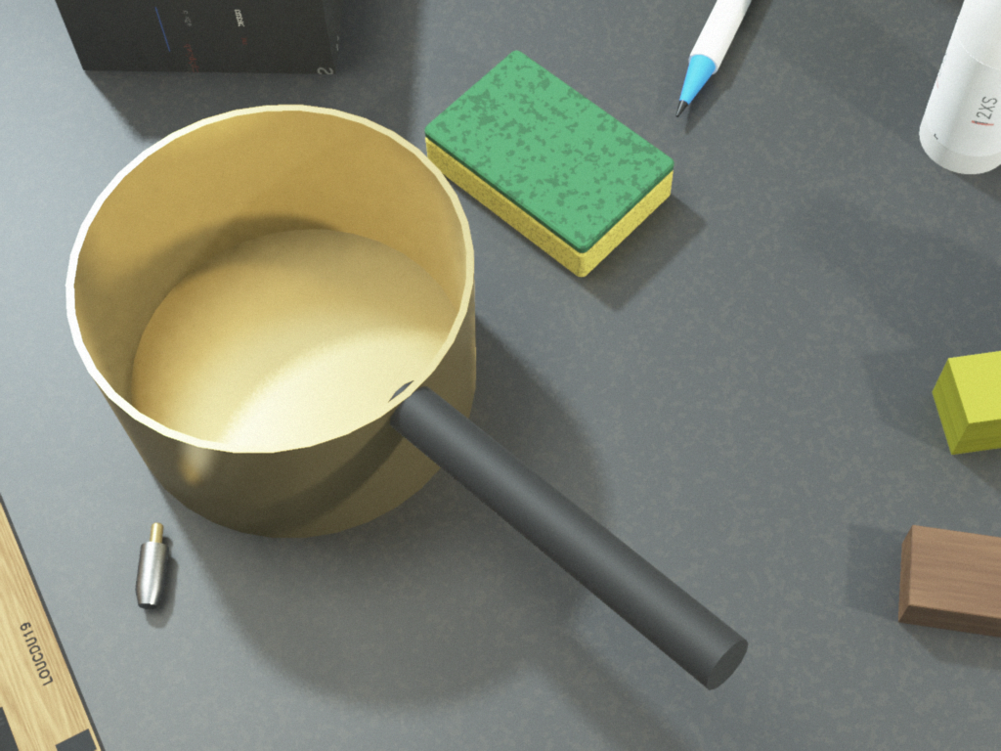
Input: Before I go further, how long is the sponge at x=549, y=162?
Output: I make the sponge at x=549, y=162 about 10.9 centimeters.
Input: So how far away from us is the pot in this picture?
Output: The depth is 73.5 centimeters.
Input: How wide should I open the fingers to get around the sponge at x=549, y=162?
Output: 7.3 centimeters
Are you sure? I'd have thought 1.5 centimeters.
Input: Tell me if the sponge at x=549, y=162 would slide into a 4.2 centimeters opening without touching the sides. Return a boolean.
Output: False
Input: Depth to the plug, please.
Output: 67.2 centimeters.
